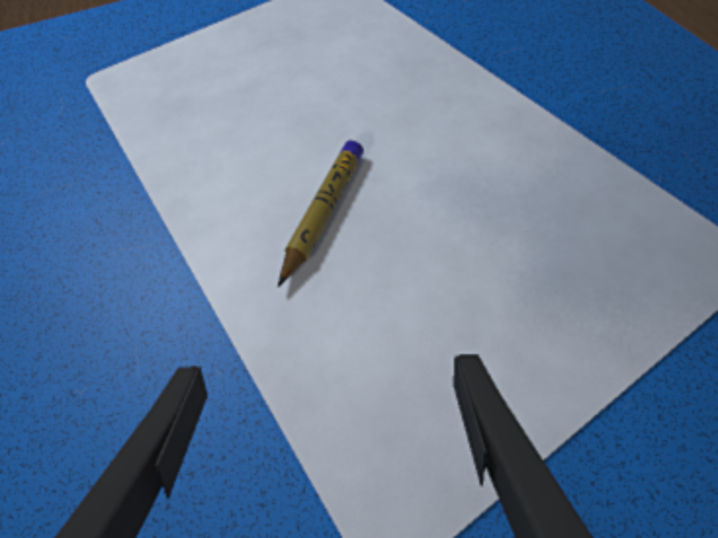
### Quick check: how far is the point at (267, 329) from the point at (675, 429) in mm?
213 mm

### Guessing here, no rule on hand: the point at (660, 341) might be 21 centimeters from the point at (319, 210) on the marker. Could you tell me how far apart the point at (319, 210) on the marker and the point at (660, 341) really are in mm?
203 mm

